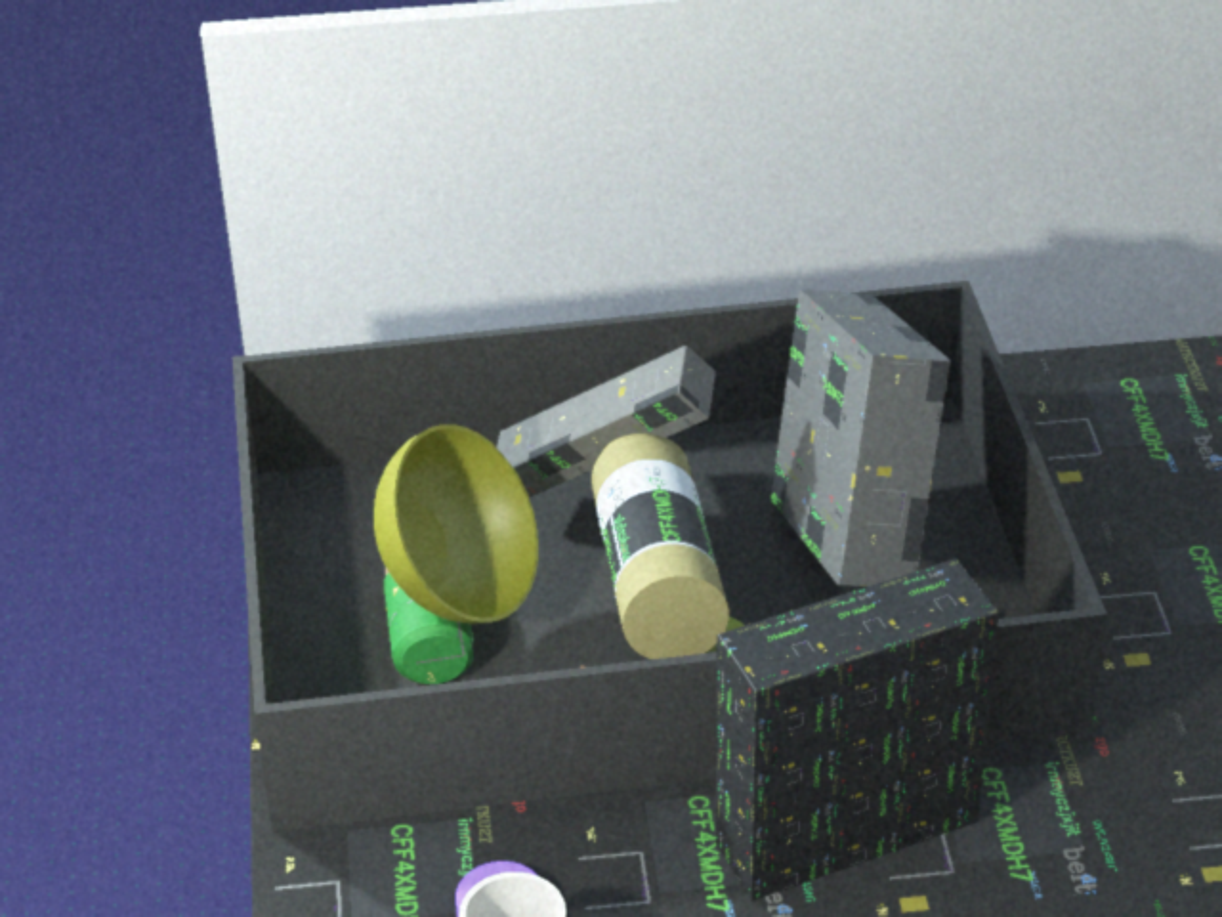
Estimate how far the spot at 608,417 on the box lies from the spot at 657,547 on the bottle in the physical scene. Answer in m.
0.16 m
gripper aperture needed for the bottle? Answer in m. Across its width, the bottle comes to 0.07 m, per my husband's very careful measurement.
0.07 m
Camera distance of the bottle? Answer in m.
1.81 m
